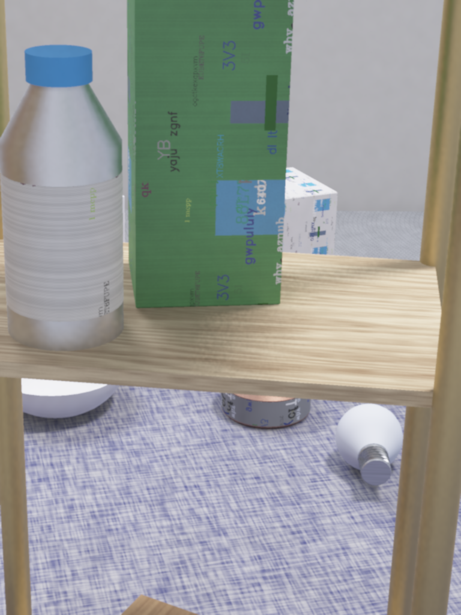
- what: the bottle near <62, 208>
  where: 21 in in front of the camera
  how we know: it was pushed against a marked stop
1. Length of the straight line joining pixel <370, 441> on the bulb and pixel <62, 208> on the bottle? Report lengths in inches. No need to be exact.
21
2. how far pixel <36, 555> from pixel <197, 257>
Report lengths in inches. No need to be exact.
16
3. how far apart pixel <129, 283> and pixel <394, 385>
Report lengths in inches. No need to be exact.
7
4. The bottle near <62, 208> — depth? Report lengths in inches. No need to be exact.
21
